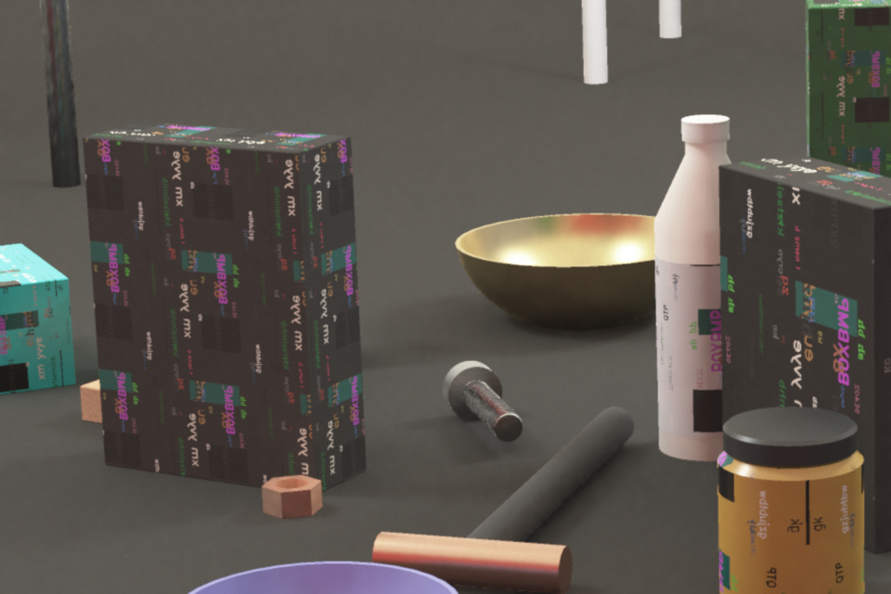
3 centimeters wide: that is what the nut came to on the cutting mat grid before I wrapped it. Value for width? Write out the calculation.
True size = 3.0 cm (your figure)
There's nothing to calculate: the width is 3.0 cm.
